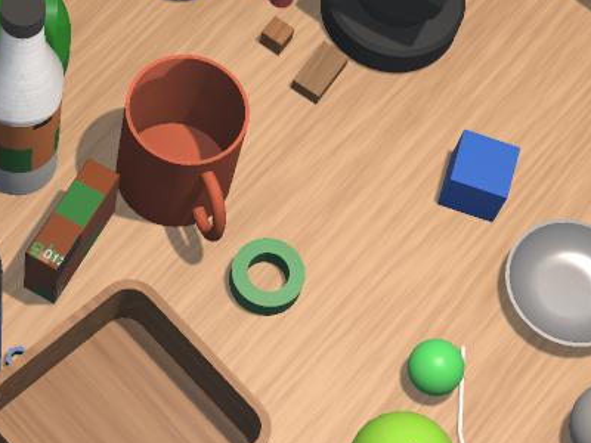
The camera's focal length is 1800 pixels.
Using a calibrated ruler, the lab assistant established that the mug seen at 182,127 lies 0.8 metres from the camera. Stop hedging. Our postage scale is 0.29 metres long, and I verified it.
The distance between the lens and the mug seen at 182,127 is 0.8 metres.
